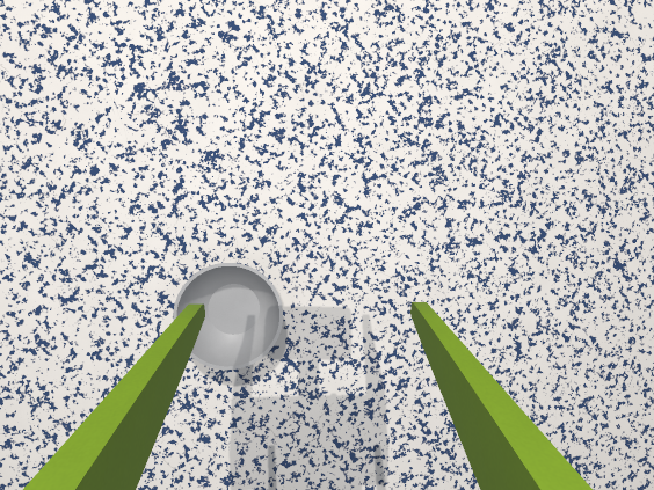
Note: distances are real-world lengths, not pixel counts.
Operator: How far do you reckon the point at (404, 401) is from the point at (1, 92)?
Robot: 468 millimetres
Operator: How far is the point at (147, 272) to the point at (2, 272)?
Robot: 125 millimetres
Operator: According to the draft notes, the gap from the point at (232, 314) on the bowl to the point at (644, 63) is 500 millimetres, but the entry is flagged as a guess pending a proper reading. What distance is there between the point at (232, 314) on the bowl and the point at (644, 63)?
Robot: 487 millimetres
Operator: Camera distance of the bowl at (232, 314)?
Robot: 317 millimetres
